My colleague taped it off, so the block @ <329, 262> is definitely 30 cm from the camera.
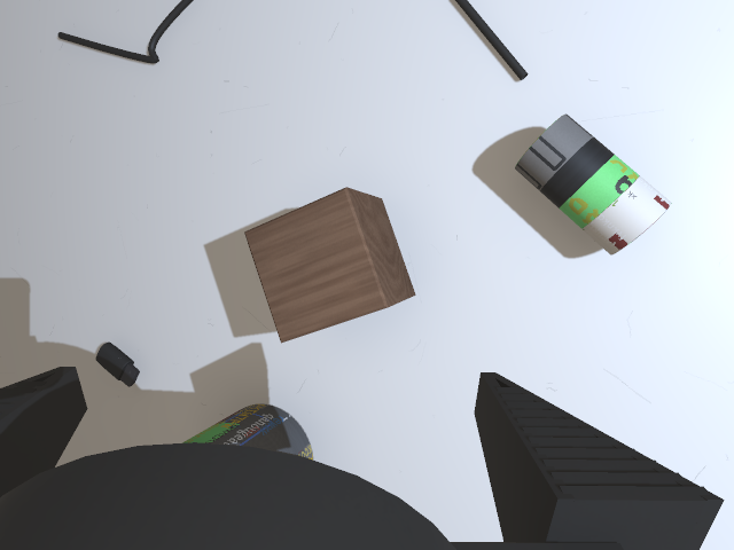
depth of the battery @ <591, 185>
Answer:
Depth: 28.1 cm.
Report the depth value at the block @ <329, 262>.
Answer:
The camera is 30 cm from the block @ <329, 262>.
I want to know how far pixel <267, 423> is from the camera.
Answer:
That's 37.4 cm.
